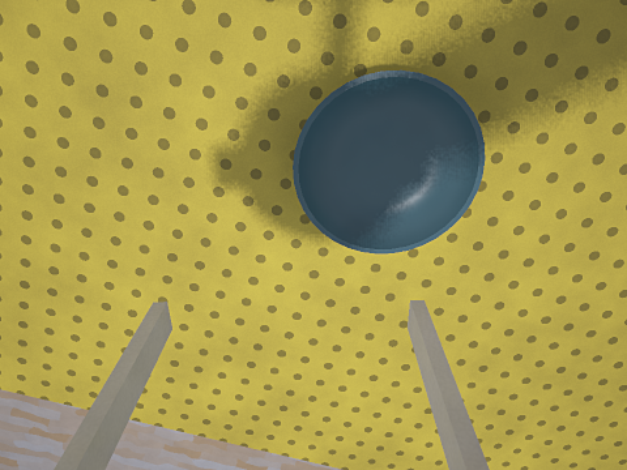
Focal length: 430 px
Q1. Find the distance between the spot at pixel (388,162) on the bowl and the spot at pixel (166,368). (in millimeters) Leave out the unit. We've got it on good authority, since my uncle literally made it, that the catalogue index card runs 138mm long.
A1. 223

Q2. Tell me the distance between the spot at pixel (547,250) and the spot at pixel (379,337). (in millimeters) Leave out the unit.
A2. 124

